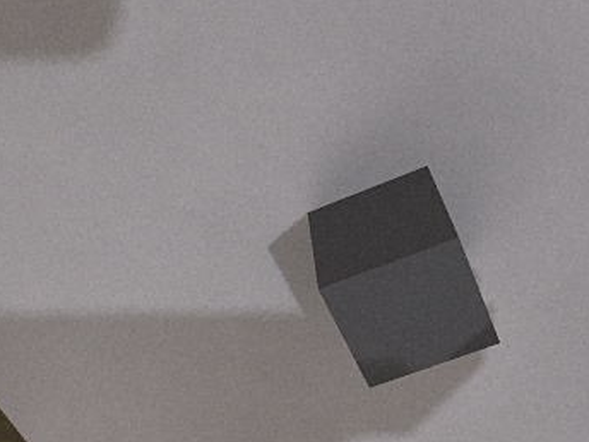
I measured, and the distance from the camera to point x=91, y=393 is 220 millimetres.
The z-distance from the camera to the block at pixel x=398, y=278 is 166 millimetres.
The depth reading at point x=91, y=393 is 220 millimetres.
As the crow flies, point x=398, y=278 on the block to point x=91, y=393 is 102 millimetres.
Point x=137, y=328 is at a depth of 209 millimetres.
